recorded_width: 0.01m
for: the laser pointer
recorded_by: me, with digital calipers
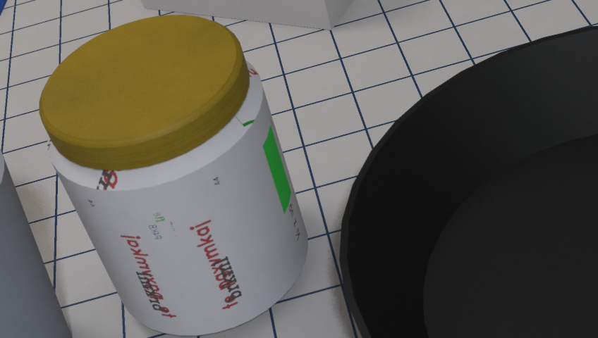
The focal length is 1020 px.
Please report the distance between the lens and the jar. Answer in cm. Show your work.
Actual size ~ 8.6 cm
Edges: (82, 223), (274, 127)
Size in pixels = sqrt((274 - 82)**2 + (223 - 127)**2) = 215 px
Distance = focal length * actual size / size in pixels = 1020 * 8.6 / 215 = 40.8 cm
